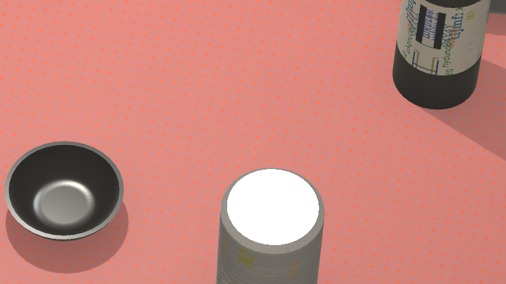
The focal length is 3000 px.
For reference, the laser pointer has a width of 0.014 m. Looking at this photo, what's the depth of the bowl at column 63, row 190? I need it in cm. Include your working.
Real size ≈ 8.0 cm
Endpoints: (4, 191), (123, 191)
Apparent size = 123 - 4 = 119 px
Depth = focal length × real size / apparent size = 3000 × 8.0 / 119 = 201.7 cm
